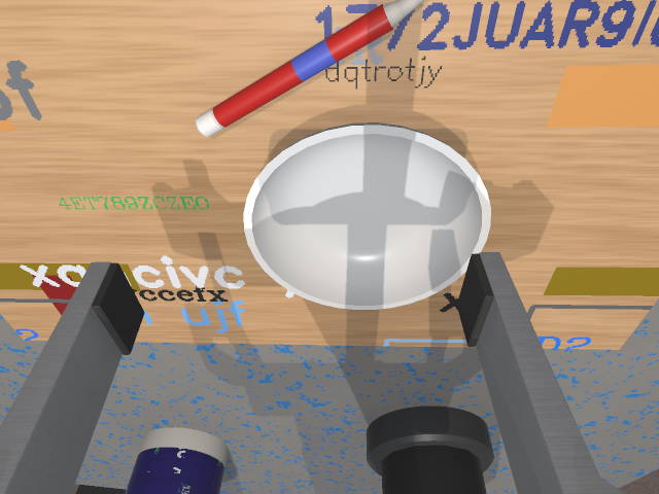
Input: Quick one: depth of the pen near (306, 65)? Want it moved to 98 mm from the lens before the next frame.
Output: 134 mm.
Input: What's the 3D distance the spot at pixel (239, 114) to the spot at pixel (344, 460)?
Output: 325 mm.
